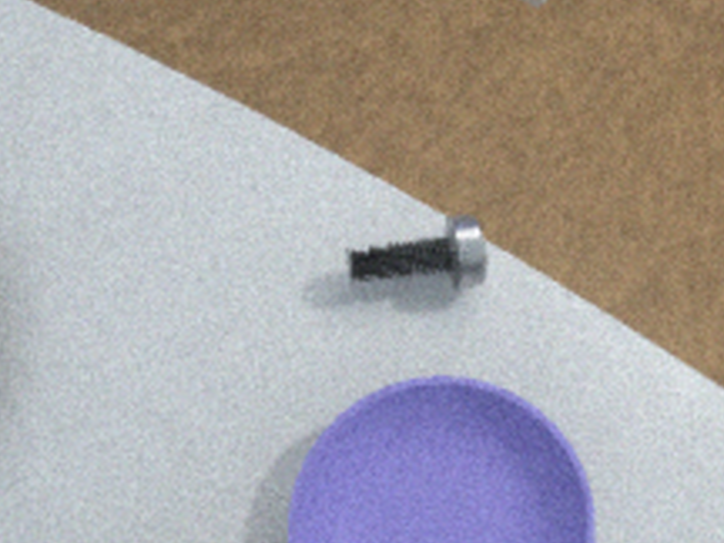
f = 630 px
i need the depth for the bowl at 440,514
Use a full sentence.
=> Relative to the camera, the bowl at 440,514 sits at a depth of 0.231 m.
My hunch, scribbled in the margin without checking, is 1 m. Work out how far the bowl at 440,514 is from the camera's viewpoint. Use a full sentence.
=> The range from the camera to the bowl at 440,514 is 0.231 m.
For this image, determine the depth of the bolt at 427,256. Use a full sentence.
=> The distance between the lens and the bolt at 427,256 is 0.253 m.
